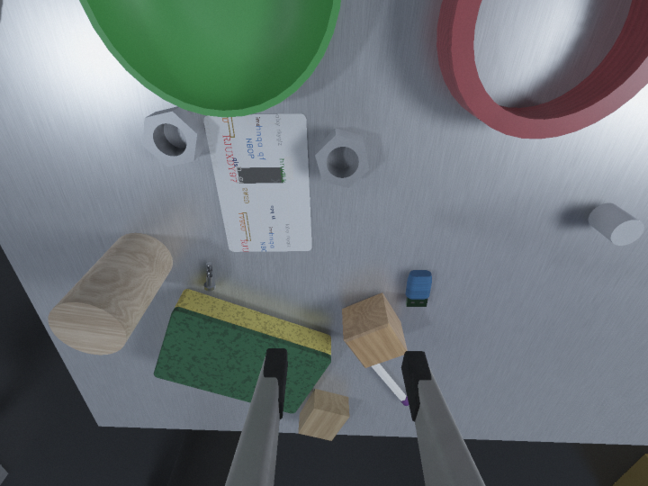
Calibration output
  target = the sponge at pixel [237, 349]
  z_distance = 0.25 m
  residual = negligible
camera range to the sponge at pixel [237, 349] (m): 0.25
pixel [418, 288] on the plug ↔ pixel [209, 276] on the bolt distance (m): 0.142
